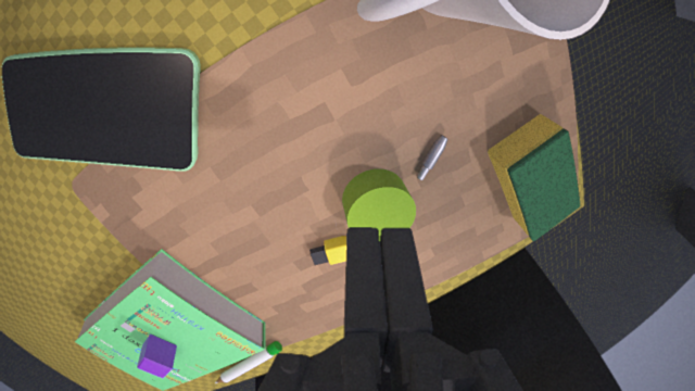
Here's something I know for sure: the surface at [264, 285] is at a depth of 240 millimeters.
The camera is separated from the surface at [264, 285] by 240 millimeters.
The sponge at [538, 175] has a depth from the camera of 183 millimeters.
